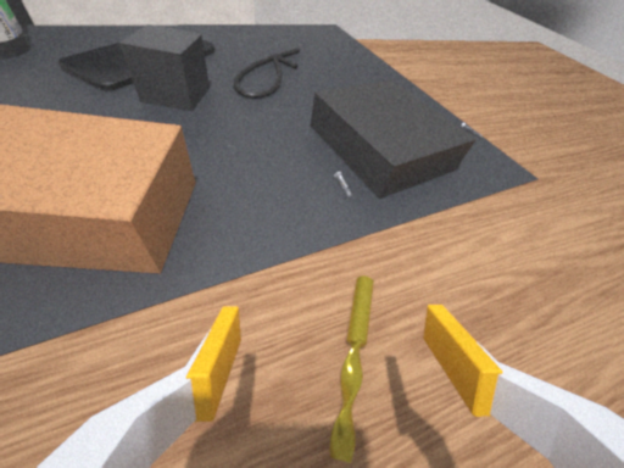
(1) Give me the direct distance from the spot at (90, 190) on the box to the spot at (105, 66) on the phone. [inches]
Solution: 9.7 inches
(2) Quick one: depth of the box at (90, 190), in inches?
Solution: 5.5 inches
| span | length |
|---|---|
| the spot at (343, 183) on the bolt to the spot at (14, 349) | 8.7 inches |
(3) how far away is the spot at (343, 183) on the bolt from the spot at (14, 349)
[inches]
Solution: 8.7 inches
